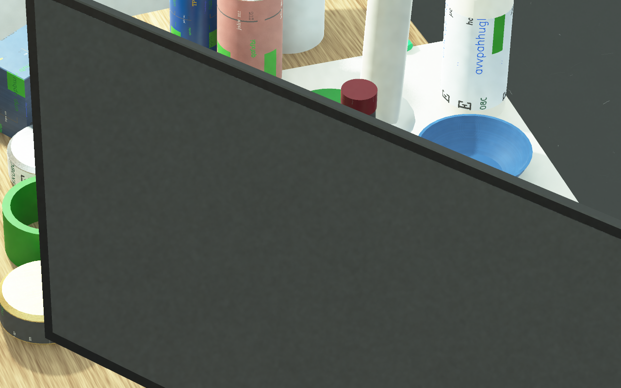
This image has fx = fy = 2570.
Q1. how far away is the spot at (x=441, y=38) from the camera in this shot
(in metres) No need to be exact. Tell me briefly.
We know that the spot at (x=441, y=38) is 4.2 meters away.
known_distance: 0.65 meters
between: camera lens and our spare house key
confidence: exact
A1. I'll go with the given 4.2 meters.

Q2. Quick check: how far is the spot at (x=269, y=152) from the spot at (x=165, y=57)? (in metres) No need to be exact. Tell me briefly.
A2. I get 0.1 meters.

